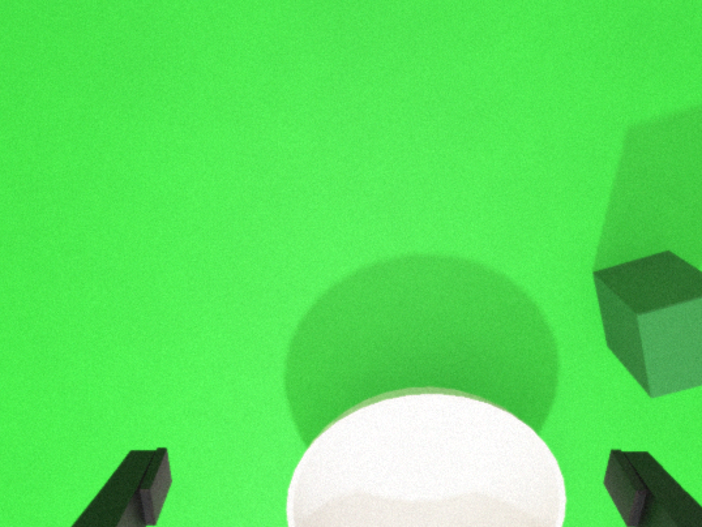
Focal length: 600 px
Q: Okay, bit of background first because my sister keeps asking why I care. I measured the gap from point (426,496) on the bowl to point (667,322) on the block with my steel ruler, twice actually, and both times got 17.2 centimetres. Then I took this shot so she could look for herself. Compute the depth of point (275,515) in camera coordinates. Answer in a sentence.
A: Point (275,515) has a depth from the camera of 36.1 centimetres.
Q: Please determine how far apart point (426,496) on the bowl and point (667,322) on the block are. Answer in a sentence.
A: Measured in 3D, the distance from point (426,496) on the bowl to point (667,322) on the block is 17.2 centimetres.
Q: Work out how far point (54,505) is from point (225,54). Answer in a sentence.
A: Point (54,505) and point (225,54) are 28.6 centimetres apart.
